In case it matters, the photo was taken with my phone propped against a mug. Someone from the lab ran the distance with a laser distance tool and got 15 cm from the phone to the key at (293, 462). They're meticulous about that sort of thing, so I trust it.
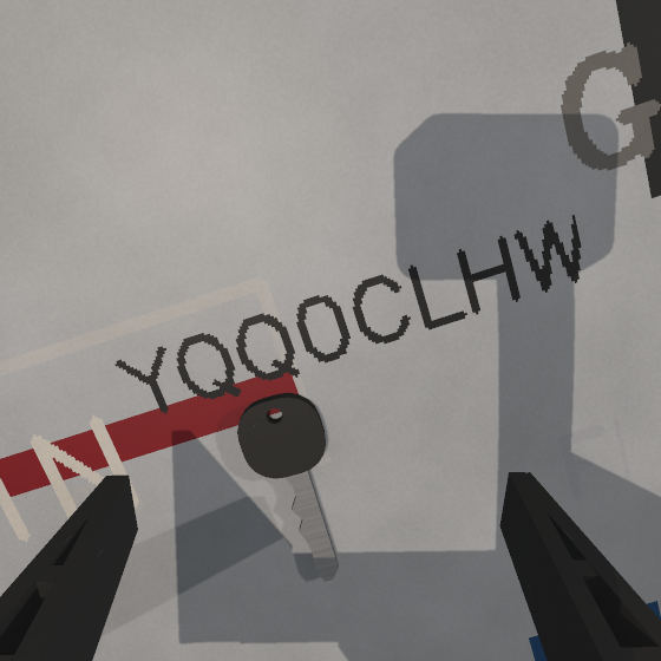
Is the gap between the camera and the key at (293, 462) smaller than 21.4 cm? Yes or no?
Yes
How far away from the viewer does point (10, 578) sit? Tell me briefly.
Point (10, 578) has a depth from the camera of 16 cm.
